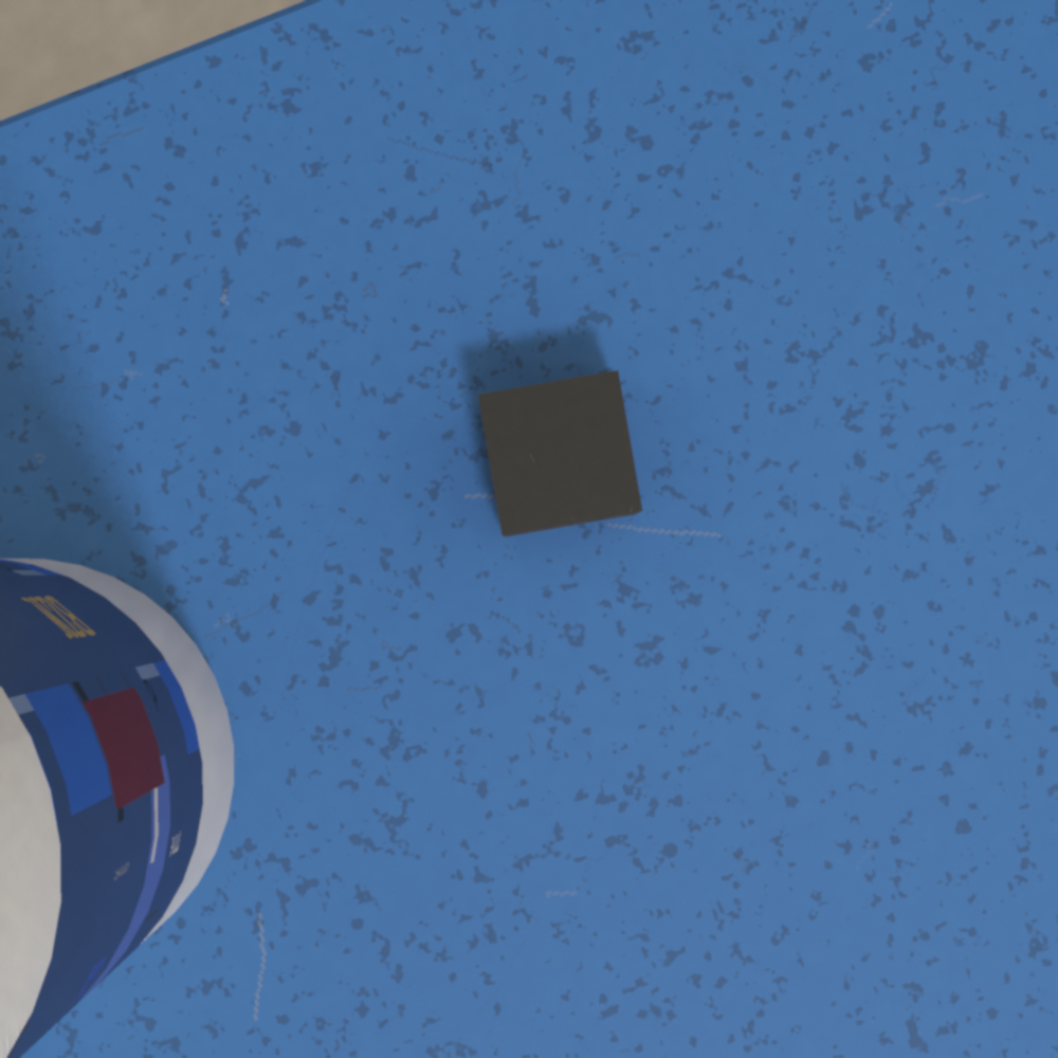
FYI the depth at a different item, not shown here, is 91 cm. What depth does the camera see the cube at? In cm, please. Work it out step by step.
Physical span: about 2.8 cm
Opposite edges: (489, 466), (629, 441)
Span in the image = sqrt((629 - 489)^2 + (466 - 441)^2) = 142 px
Focal length: about 2030 px
Depth = focal length * physical span / span in the image = 2030 * 2.8 / 142 = 40.0 cm
